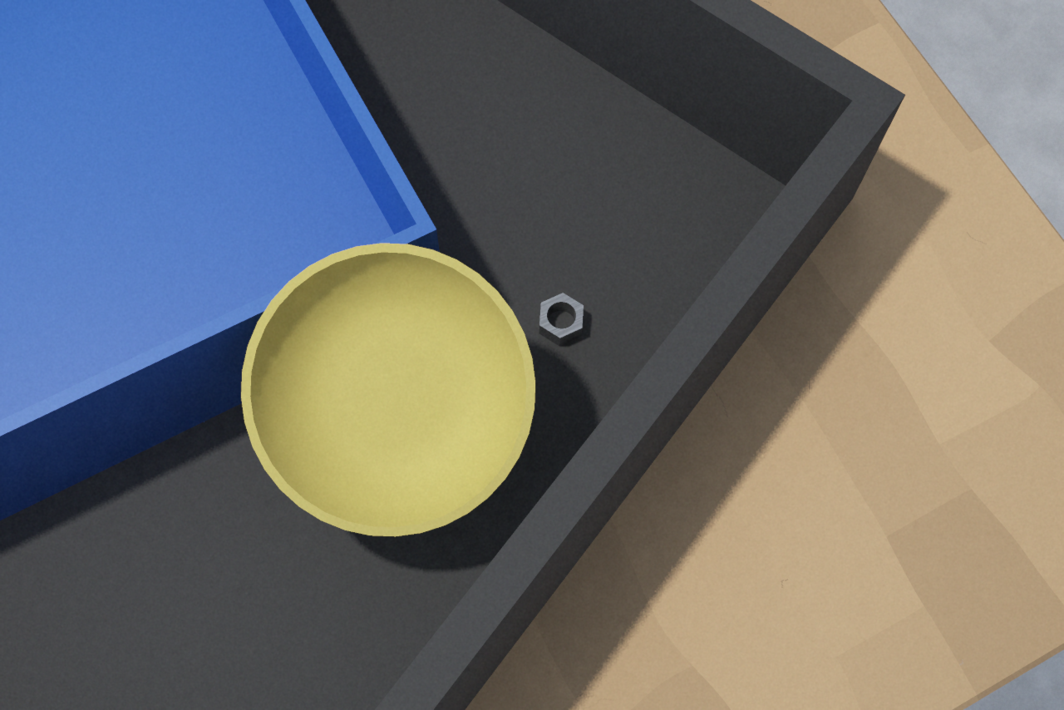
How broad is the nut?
0.6 inches.
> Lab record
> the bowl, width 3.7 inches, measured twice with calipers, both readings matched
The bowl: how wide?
3.7 inches.
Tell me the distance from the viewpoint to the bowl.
16.9 inches.
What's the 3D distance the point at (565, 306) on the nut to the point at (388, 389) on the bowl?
3.3 inches.
